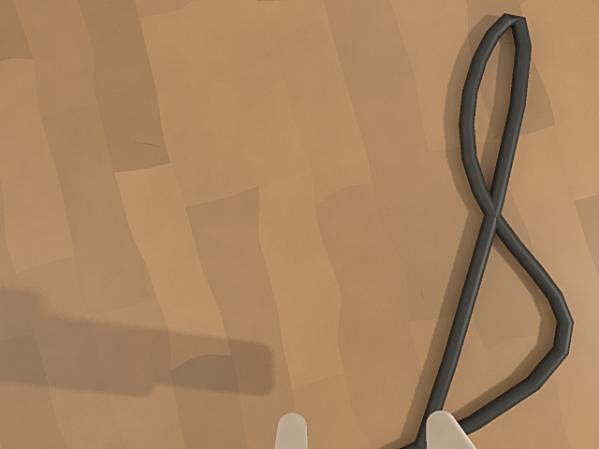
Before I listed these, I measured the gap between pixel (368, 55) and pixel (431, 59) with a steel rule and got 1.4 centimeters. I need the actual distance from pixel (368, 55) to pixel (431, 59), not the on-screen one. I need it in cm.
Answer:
1.4
